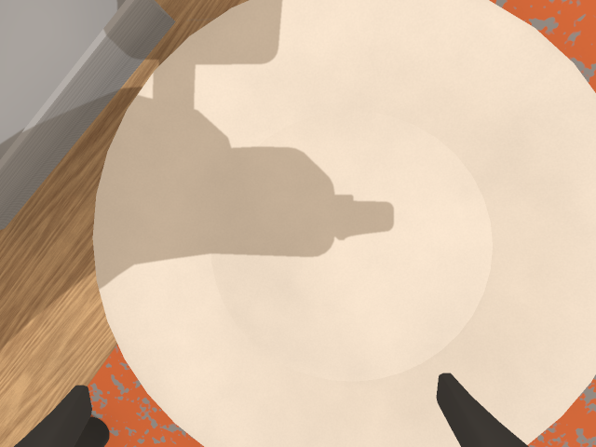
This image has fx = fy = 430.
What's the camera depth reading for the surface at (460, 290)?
about 18.9 centimetres

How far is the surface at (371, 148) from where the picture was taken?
about 18 centimetres

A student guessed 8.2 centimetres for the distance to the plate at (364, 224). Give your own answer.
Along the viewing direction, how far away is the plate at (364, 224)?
about 18.6 centimetres

